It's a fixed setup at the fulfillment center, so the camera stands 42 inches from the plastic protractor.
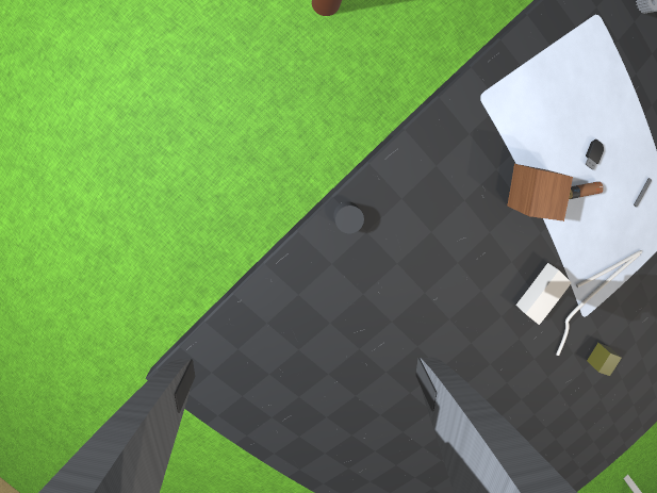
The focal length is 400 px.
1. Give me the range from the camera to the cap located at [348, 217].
15 inches
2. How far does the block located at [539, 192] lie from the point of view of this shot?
14 inches
